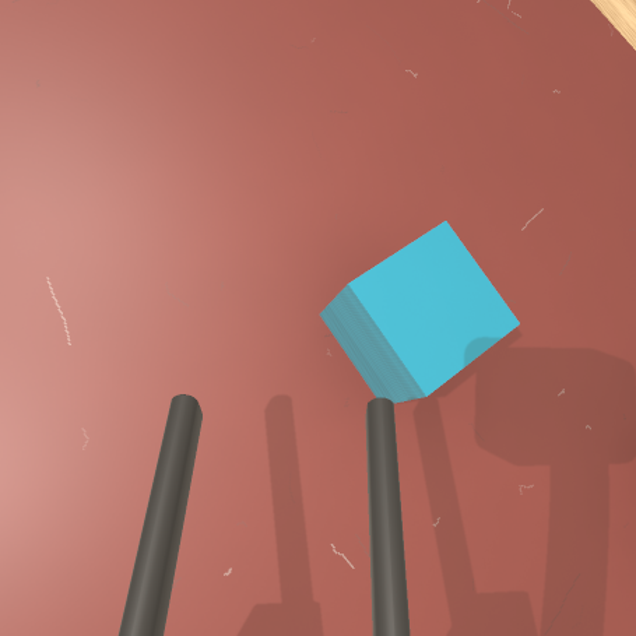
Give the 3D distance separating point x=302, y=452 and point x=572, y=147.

0.17 m

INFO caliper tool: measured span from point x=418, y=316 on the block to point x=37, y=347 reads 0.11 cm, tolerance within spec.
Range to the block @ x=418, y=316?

0.152 m

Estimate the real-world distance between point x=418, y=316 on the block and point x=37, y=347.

I think there's been a mix-up: it looks like 0.114 m, not 0.11 cm.

